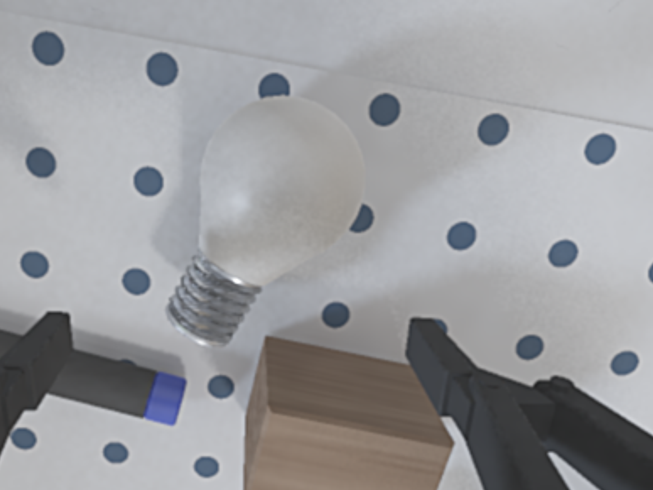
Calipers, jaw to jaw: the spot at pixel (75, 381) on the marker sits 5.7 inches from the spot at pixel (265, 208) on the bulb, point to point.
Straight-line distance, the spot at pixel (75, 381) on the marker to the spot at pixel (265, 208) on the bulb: 5.7 inches.
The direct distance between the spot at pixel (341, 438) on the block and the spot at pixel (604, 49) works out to 8.6 inches.
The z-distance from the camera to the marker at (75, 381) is 9.8 inches.
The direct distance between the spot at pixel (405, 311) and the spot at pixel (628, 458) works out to 6.1 inches.
